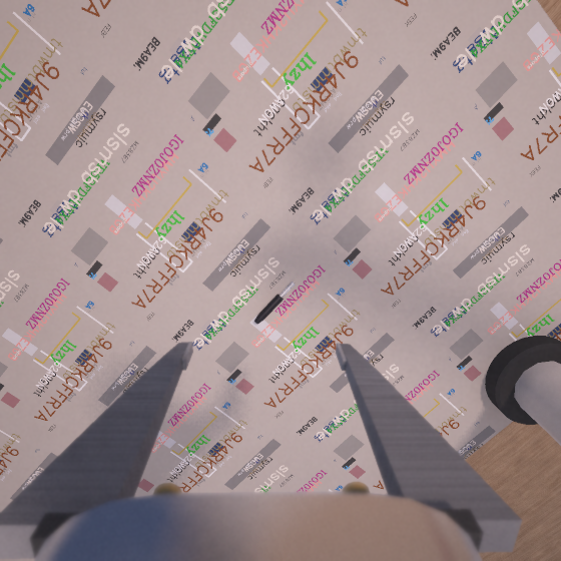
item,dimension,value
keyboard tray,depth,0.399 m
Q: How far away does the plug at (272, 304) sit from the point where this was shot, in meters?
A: 0.33 m.
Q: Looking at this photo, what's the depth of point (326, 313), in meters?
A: 0.342 m.
